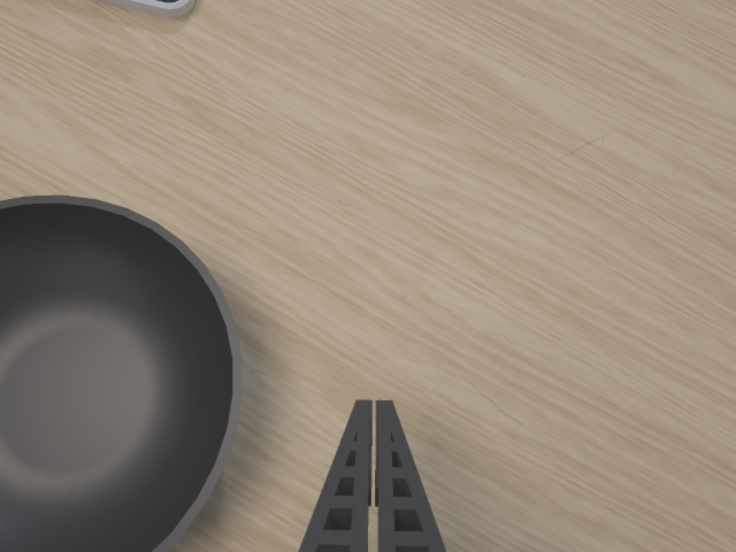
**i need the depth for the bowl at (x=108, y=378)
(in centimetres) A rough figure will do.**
roughly 20 centimeters

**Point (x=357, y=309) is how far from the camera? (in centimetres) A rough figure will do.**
roughly 22 centimeters

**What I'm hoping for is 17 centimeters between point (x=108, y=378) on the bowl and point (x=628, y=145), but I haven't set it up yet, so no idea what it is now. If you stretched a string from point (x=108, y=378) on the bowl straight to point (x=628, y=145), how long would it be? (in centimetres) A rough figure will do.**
roughly 25 centimeters

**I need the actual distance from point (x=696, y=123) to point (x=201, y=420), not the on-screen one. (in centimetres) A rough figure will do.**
roughly 27 centimeters

